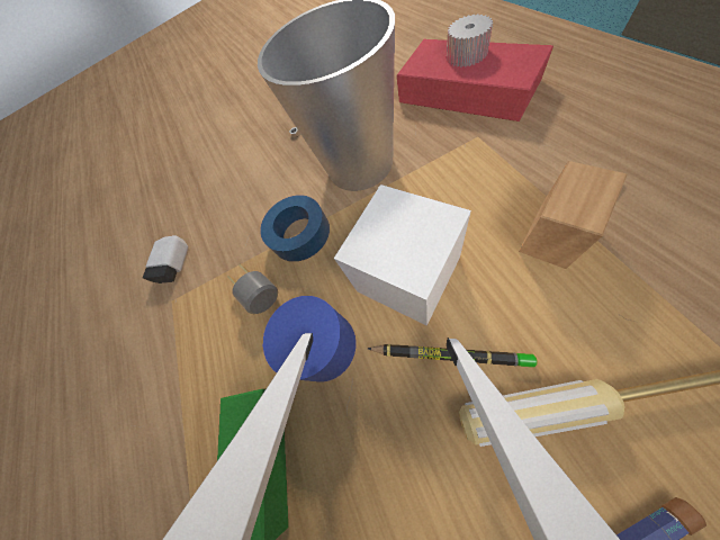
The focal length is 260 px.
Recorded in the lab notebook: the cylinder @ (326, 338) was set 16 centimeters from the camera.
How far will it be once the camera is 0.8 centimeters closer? 15.2 centimeters
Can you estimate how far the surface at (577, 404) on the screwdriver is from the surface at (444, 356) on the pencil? 6.9 centimeters
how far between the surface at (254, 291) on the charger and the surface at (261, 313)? 3.1 centimeters
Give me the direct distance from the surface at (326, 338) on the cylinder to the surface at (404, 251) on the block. 7 centimeters
